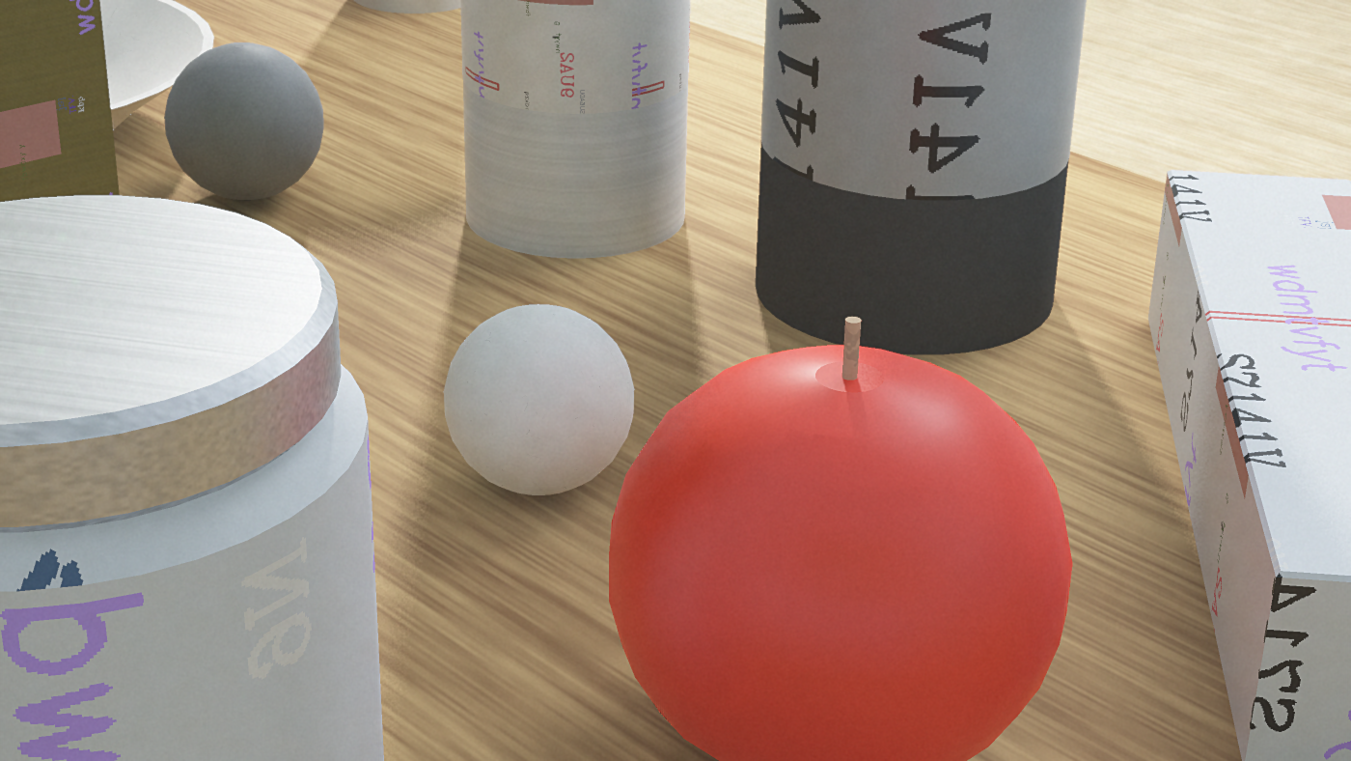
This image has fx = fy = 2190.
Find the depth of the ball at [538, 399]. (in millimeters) 439
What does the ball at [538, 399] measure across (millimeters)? 39
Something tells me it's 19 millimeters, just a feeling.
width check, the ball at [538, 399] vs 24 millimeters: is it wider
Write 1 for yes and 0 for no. 1
